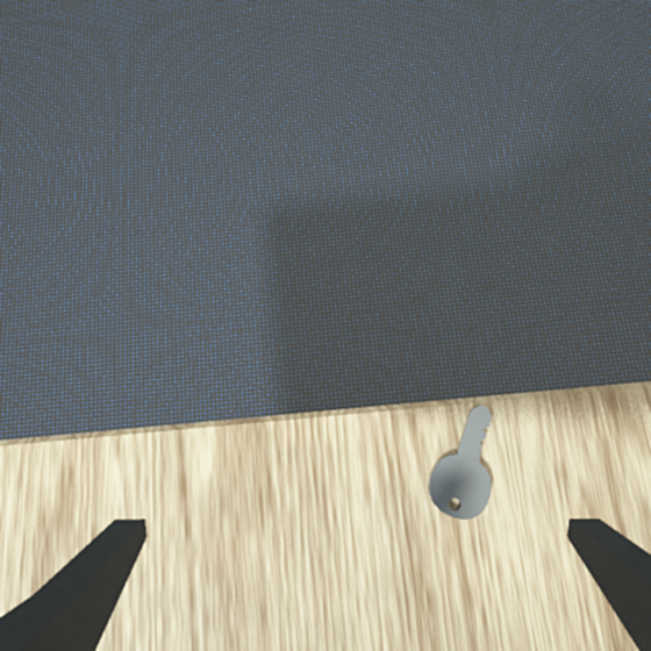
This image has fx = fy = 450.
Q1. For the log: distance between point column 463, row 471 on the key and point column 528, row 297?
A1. 106.2 centimeters

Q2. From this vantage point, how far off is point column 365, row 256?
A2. 113.2 centimeters

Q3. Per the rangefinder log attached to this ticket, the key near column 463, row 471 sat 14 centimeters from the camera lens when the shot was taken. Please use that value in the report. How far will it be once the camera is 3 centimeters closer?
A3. 11 centimeters

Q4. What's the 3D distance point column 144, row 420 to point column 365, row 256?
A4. 61.4 centimeters

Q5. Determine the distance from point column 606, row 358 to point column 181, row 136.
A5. 112.1 centimeters

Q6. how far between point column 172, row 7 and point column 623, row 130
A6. 119.4 centimeters

